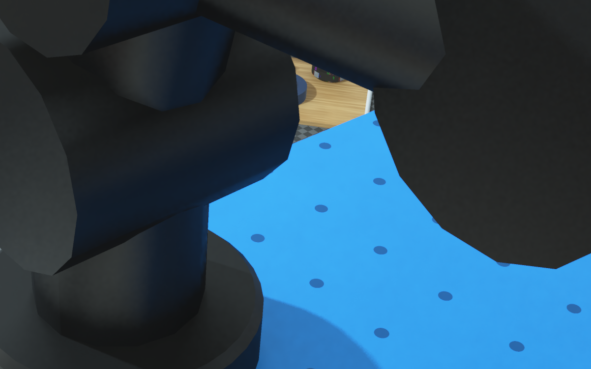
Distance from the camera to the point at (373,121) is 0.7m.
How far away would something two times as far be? 1.4m
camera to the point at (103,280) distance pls About 0.441m
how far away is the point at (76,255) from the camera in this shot About 0.397m
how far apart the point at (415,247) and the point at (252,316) About 0.14m
